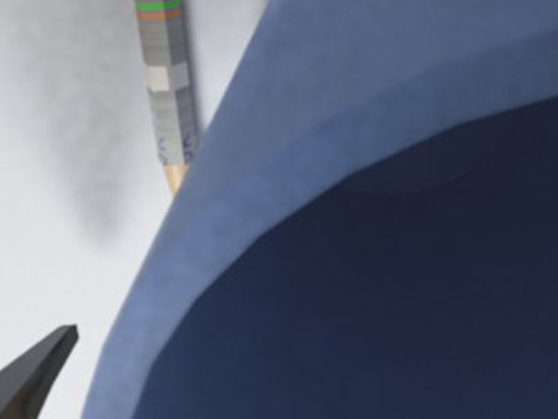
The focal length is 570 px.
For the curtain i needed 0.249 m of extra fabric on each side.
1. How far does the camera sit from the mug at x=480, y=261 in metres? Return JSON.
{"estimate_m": 0.115}
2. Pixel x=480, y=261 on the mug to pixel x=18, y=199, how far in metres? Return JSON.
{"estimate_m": 0.123}
